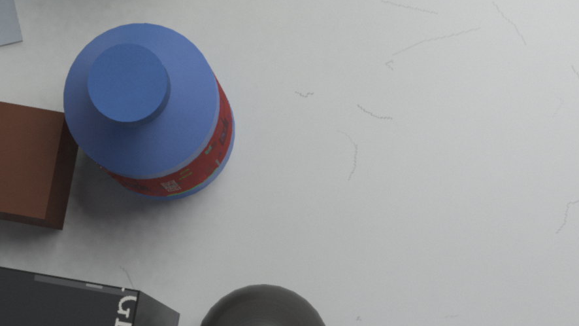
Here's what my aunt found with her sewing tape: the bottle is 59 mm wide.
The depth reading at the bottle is 809 mm.
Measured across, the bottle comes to 59 mm.
